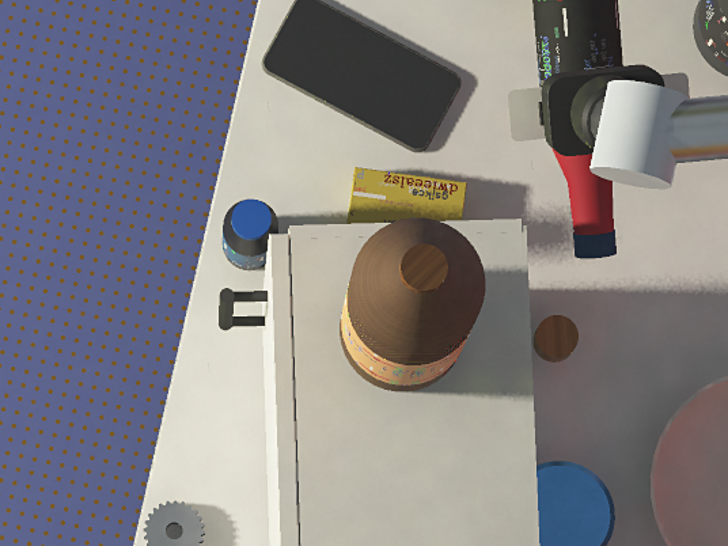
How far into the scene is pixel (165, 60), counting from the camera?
That's 4.43 metres.

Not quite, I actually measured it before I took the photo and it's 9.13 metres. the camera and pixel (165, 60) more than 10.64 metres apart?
No.

